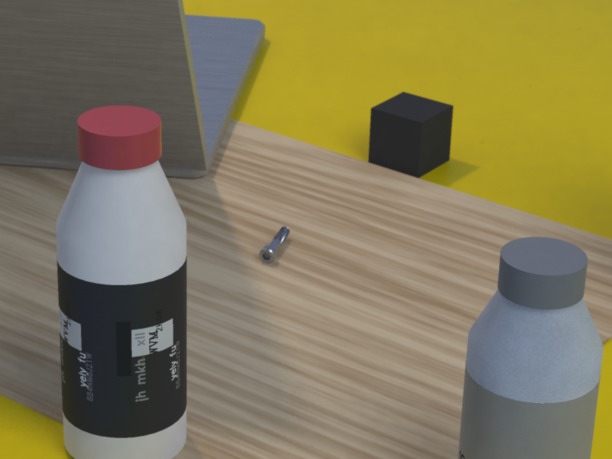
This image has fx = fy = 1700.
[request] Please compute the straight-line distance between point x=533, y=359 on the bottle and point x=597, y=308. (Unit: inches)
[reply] 8.4 in
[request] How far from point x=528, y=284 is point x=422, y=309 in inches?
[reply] Close to 8.1 in.
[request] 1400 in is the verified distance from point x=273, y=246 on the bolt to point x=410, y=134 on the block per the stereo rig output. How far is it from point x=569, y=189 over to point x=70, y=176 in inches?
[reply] roughly 10.4 in
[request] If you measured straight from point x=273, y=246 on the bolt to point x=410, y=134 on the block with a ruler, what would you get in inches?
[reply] I think there's been a mix-up: it looks like 5.1 in, not 1400 in.
